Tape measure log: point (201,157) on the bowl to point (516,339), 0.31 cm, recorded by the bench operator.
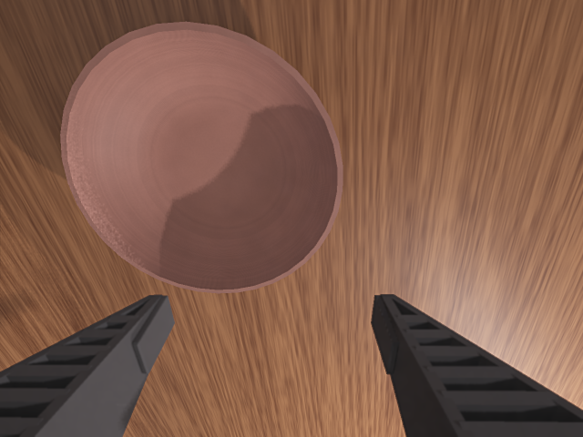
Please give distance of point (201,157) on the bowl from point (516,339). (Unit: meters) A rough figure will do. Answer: It looks closer to 0.31 metres, so I'd double-check that 0.31 cm.
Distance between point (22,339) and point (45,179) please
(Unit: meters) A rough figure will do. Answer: 0.18 metres
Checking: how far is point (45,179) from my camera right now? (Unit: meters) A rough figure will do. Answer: 0.2 metres
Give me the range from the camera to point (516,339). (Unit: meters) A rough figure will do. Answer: 0.26 metres
